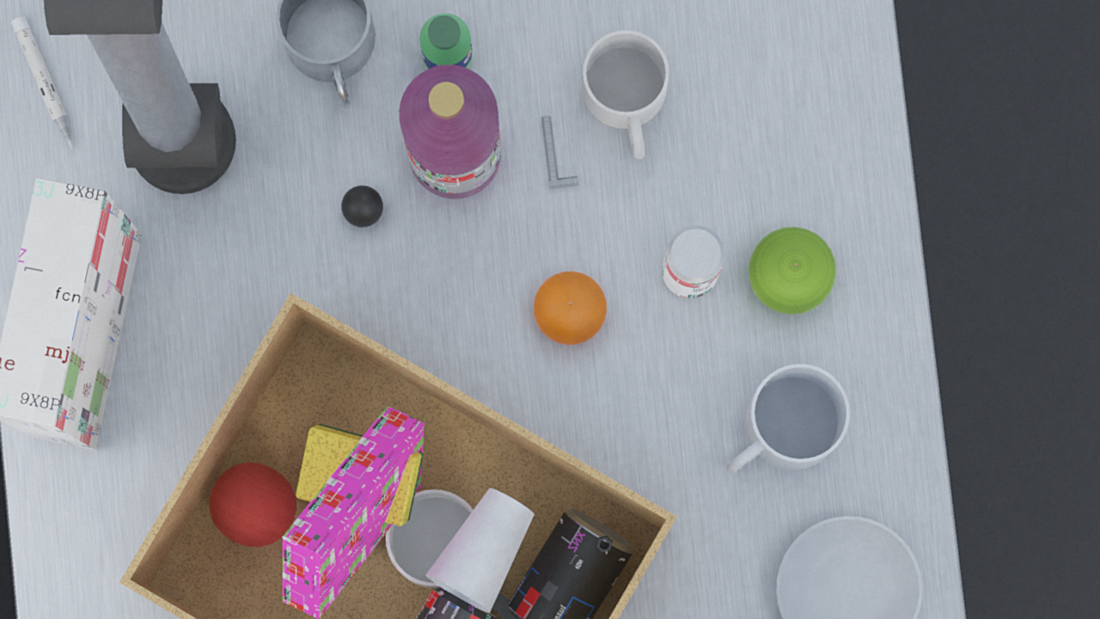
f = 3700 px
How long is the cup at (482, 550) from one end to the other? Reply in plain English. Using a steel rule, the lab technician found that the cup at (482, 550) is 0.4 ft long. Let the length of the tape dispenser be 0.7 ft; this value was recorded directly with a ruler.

It's 0.4 ft, as stated.

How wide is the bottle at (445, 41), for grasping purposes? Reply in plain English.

0.2 ft wide.

